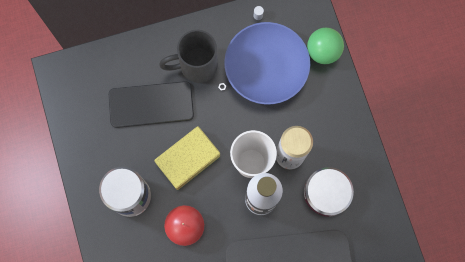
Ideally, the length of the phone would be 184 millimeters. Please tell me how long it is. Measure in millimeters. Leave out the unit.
153
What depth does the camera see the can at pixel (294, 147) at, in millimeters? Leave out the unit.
1093
